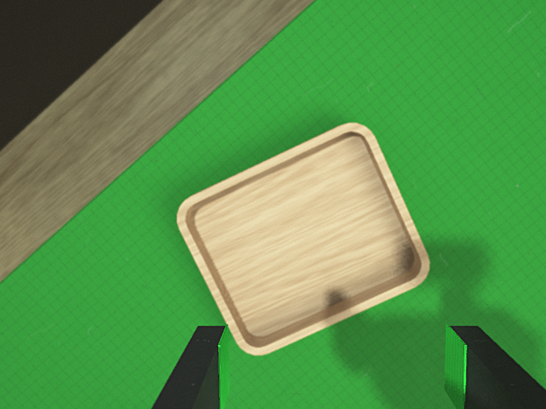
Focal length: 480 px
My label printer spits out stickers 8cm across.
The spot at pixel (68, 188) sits 118cm from the camera.
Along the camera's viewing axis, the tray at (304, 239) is 44cm out.
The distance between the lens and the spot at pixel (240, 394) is 46cm.
